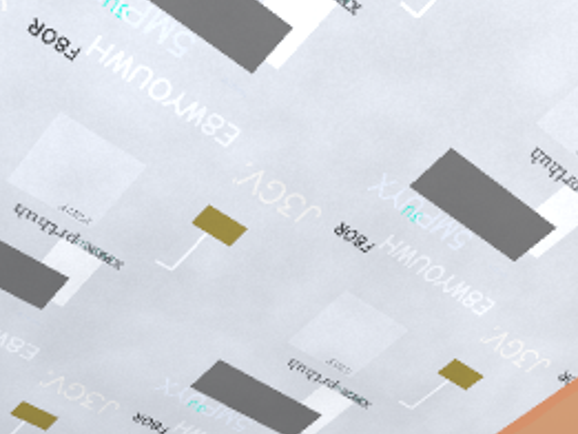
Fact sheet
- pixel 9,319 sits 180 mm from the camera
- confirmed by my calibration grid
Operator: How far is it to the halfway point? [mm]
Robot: 90
